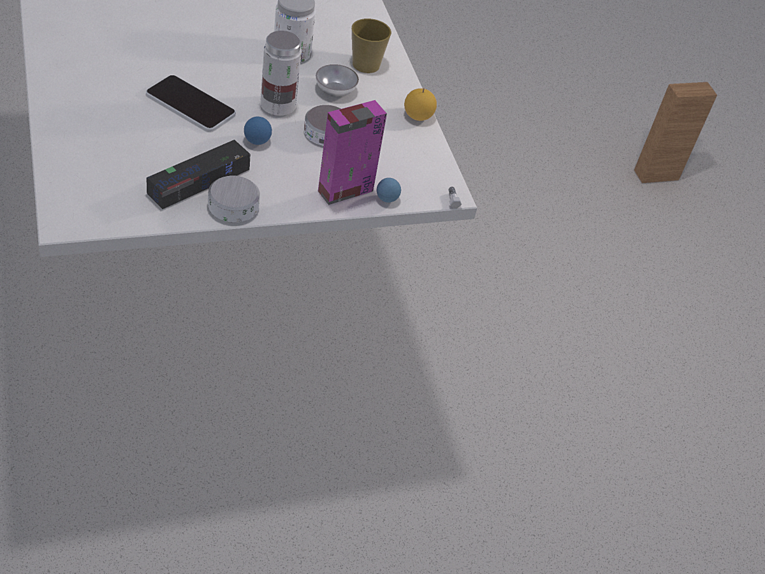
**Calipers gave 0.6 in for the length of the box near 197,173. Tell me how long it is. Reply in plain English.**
That 0.6 in doesn't fit this picture. I'd estimate 0.6 feet.

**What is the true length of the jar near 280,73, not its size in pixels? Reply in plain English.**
Maybe 0.5 feet.

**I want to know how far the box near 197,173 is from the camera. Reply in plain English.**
Depth: 5.9 feet.

